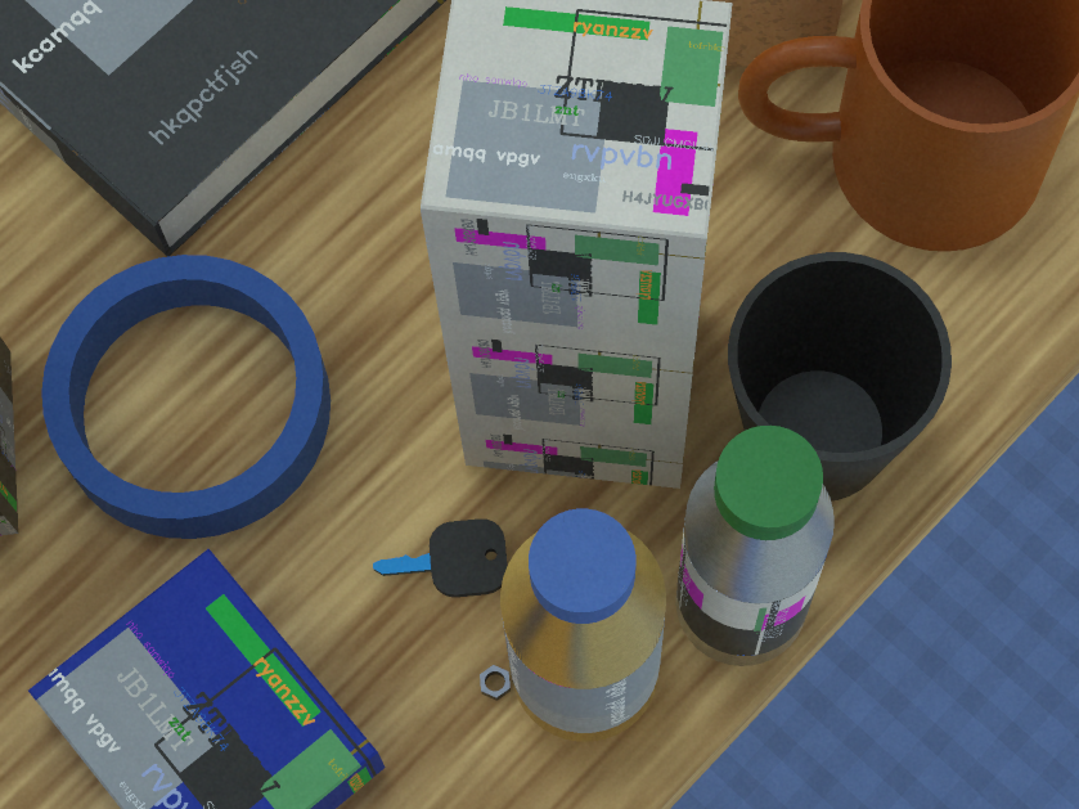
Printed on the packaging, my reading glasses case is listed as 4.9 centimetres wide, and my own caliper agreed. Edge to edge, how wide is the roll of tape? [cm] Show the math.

Depth: about 79.0 cm
Endpoints: (61, 460), (313, 334)
Span in pixels = sqrt((313 - 61)^2 + (460 - 334)^2) = 282 px
Focal length: about 2360 px
Physical span = depth * span in pixels / focal length = 79.0 * 282 / 2360 = 9.4 cm
